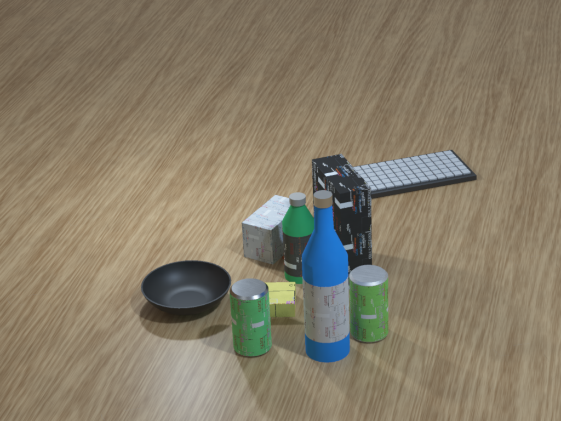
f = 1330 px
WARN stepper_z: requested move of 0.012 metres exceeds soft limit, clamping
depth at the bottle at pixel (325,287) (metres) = 2.18
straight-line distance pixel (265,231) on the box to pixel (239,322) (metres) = 0.31
